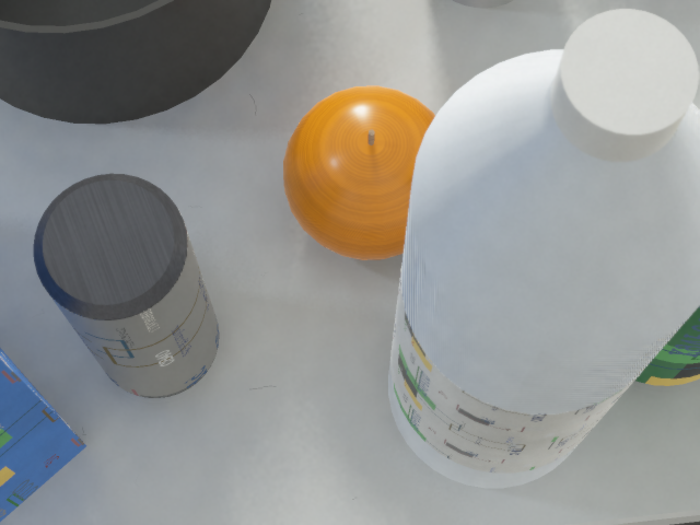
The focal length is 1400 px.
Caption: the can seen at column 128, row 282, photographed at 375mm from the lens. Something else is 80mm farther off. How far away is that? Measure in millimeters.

Going by the figure you gave, it's 455mm.

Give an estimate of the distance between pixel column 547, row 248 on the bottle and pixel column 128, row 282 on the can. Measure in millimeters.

I get 143mm.

